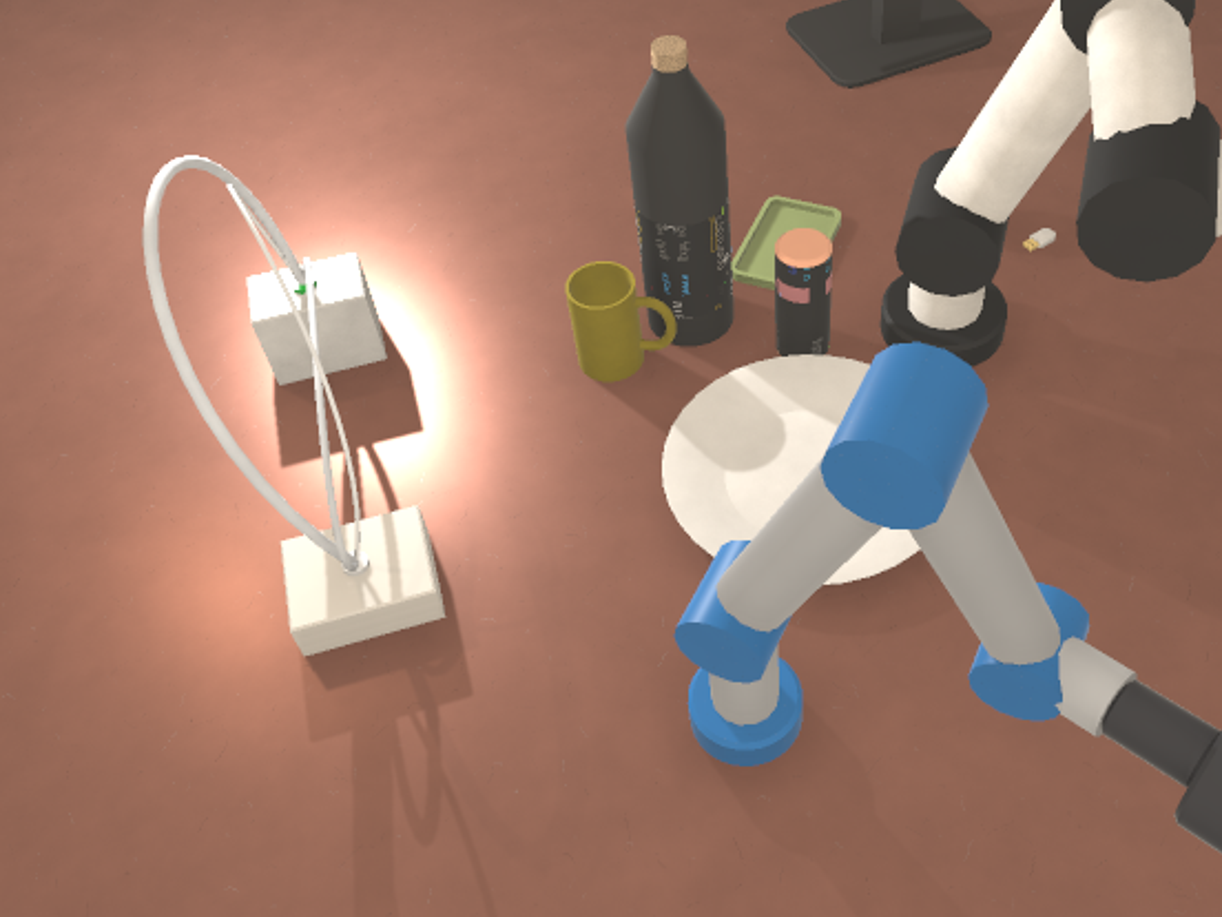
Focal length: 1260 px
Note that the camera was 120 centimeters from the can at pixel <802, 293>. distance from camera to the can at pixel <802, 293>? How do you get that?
Depth ~ 120.0 cm (given)
Answer: 120.0 cm
